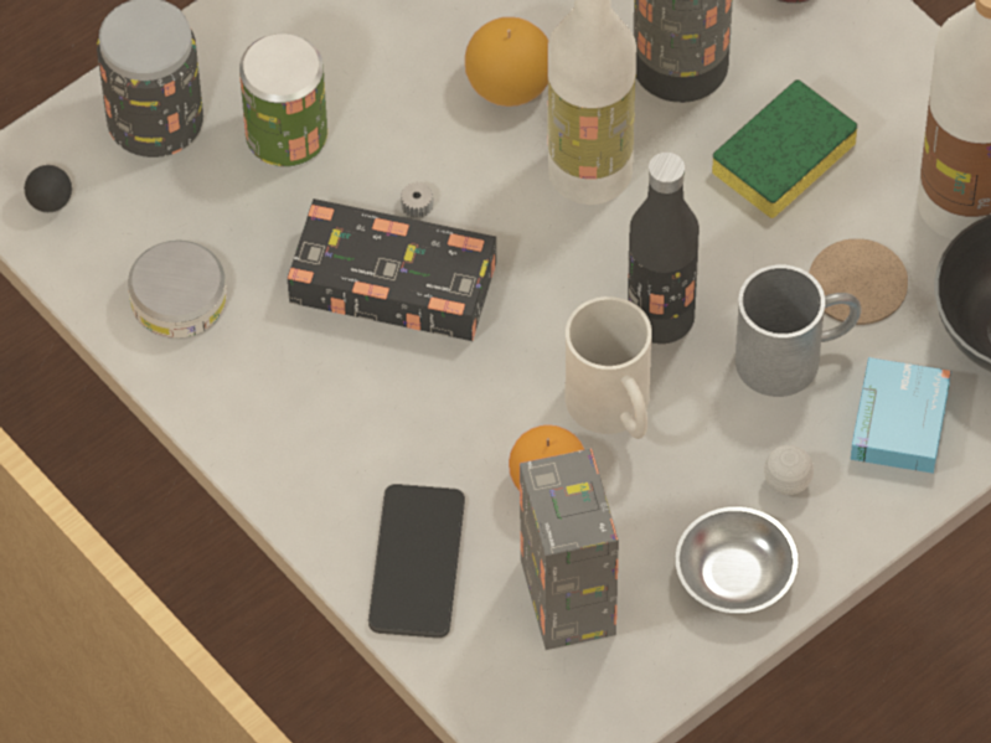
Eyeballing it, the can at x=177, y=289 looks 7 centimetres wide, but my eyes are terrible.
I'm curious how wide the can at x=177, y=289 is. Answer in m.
0.09 m
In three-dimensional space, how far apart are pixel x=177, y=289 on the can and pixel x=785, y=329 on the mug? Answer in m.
0.53 m
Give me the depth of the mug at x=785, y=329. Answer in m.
4.24 m
